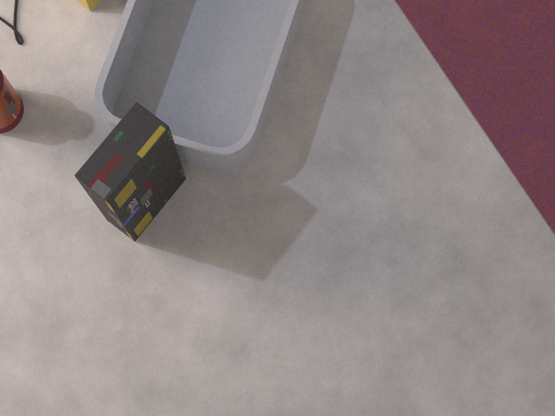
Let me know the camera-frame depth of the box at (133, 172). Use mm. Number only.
912
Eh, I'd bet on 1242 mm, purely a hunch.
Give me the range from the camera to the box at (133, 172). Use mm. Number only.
912
